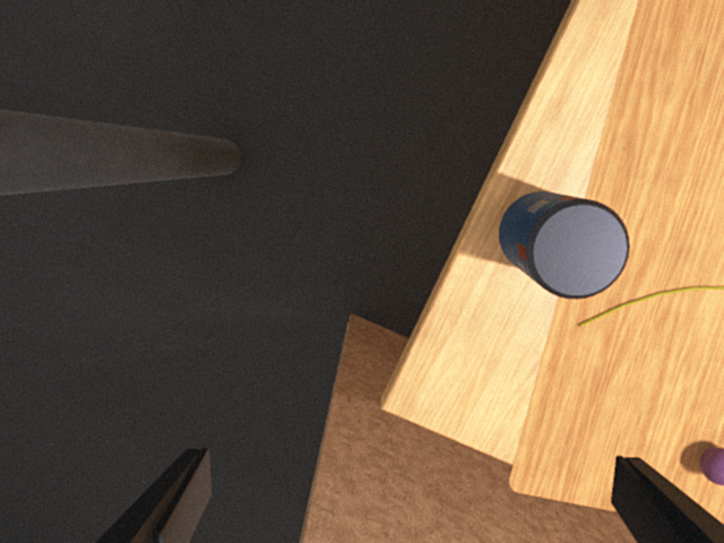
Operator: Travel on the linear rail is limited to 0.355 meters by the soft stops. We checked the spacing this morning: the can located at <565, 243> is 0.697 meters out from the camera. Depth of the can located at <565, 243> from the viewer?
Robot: 0.697 meters.
